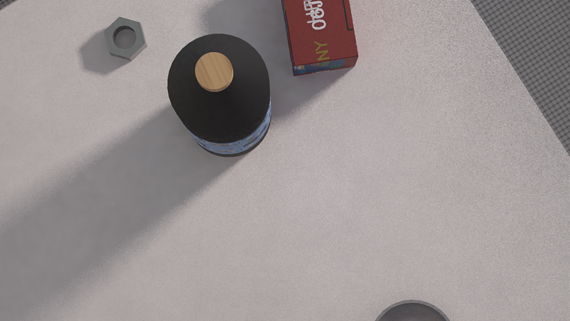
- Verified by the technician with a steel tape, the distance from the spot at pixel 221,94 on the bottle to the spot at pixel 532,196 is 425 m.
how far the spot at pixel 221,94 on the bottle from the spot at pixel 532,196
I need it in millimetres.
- About 425 millimetres, going by the photo. Is 425 m a typo?
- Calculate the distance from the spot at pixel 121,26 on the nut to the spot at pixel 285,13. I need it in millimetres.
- I'd say 174 millimetres.
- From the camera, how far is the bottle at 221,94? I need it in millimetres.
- Approximately 1070 millimetres.
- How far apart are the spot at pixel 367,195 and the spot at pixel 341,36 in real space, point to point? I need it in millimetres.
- The distance is about 171 millimetres.
